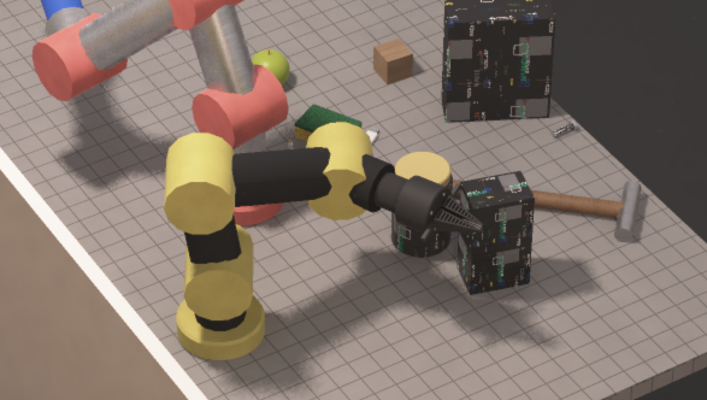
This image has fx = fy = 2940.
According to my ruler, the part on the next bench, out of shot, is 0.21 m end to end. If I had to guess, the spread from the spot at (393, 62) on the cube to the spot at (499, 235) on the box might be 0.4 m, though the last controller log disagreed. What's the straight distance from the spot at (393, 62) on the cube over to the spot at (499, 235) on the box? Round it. About 0.5 m
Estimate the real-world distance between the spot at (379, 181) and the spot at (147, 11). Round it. About 0.4 m
